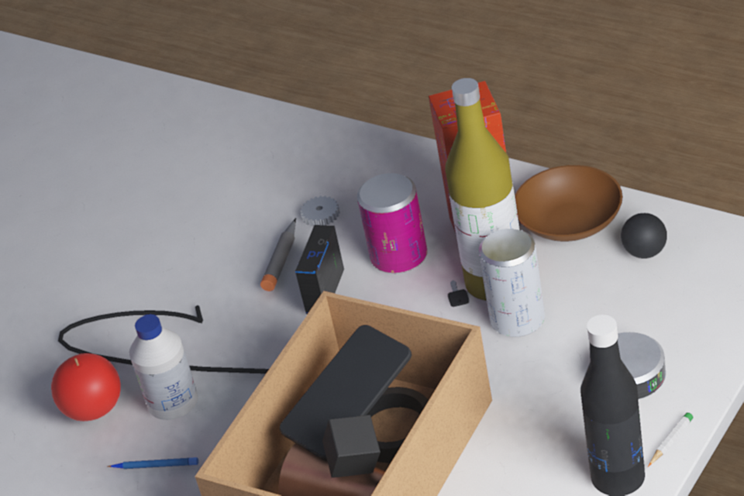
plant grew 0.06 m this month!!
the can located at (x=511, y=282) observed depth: 2.19 m
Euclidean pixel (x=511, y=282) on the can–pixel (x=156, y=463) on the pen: 0.46 m
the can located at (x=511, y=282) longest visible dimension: 0.13 m
